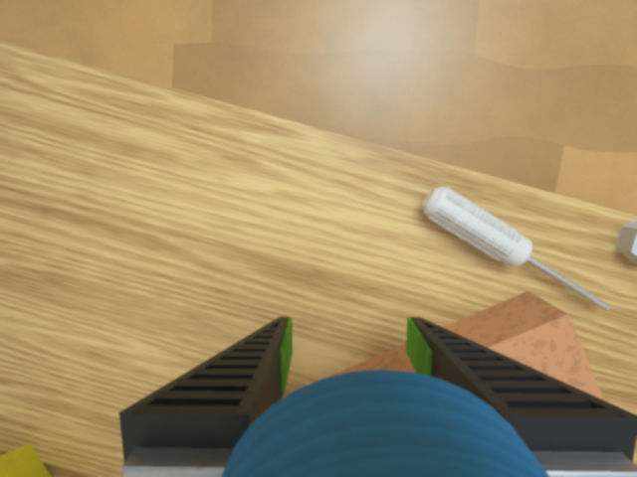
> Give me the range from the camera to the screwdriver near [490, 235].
164mm.
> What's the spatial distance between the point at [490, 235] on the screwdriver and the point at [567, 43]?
97mm.
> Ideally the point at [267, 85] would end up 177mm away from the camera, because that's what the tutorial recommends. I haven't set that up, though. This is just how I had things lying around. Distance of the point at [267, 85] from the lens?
175mm.
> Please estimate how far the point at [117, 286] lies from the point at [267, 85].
134mm.
